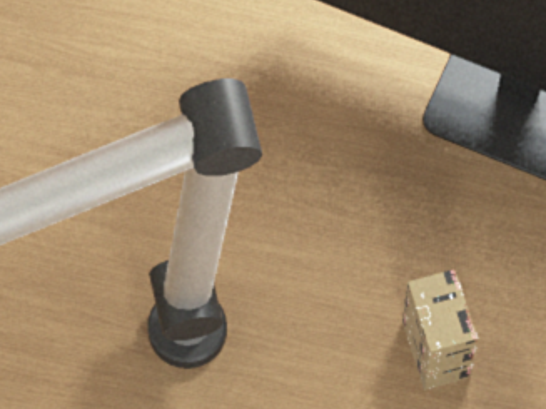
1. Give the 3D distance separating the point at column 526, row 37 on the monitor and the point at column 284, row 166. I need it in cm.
41 cm
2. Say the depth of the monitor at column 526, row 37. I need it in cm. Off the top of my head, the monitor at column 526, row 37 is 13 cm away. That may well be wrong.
463 cm
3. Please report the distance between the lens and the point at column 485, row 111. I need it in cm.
485 cm
